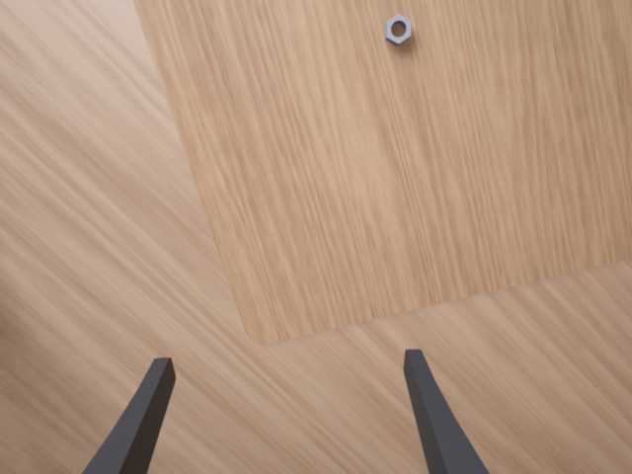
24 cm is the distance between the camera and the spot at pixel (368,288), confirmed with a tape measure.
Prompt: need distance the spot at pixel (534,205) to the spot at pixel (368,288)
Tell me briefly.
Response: 10.2 cm

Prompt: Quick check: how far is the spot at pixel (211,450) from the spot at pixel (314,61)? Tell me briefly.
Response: I get 25 cm.

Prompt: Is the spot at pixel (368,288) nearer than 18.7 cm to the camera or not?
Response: No

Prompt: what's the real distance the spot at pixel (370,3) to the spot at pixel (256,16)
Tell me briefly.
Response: It comes to 5.8 cm.

